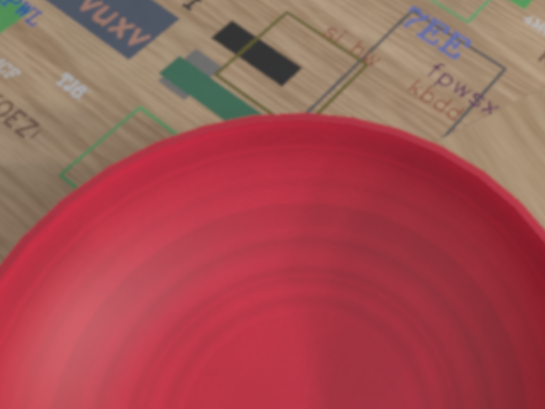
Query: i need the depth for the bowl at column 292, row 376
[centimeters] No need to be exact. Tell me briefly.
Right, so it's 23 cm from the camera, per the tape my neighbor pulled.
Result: Using the given value, 23 cm.
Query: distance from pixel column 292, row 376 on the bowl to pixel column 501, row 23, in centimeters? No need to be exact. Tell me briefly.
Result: Straight line: 16 cm.
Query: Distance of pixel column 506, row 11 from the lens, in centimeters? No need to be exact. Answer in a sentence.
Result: That's 29 cm.
